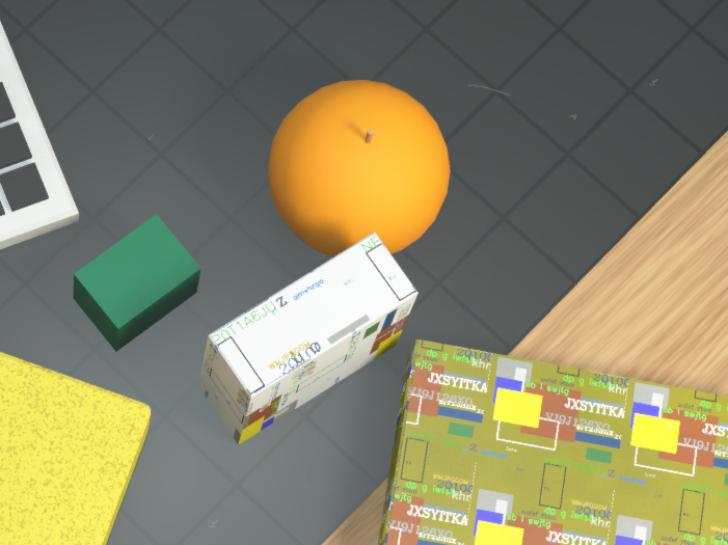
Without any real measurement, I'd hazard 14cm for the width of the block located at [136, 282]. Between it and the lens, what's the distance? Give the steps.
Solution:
Real size ~ 4.7 cm
Edges: (89, 317), (183, 248)
Apparent size = sqrt((183 - 89)**2 + (317 - 248)**2) = 117 px
Focal length ~ 2760 px
Depth = focal length * real size / apparent size = 2760 * 4.7 / 117 = 110.9 cm
